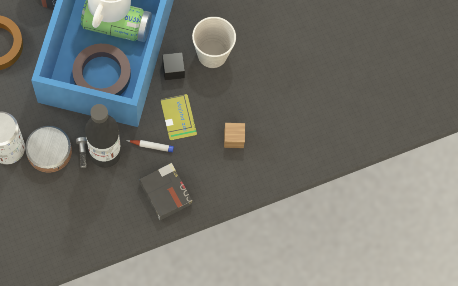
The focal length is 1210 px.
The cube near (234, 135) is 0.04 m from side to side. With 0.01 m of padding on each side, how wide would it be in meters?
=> 0.06 m
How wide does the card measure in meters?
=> Roughly 0.06 m
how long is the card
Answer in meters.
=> Roughly 0.09 m
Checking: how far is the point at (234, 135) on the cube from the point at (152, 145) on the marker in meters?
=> Roughly 0.17 m
